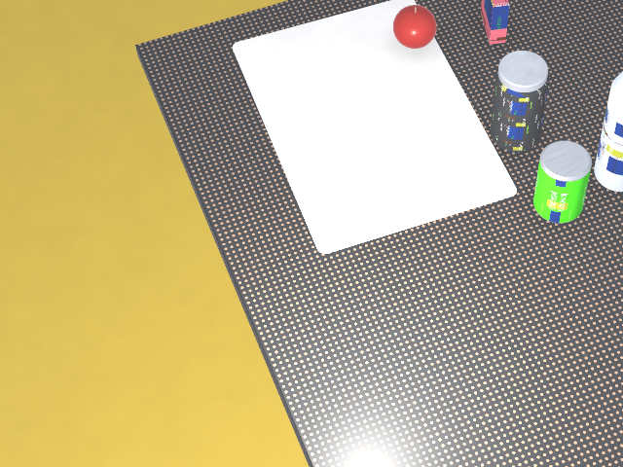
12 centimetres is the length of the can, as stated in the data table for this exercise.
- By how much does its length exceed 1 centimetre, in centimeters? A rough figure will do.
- That would be 11 centimetres.
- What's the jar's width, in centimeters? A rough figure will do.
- 7 centimetres
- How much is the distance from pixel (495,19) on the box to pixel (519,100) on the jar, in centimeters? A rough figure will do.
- Straight line: 23 centimetres.
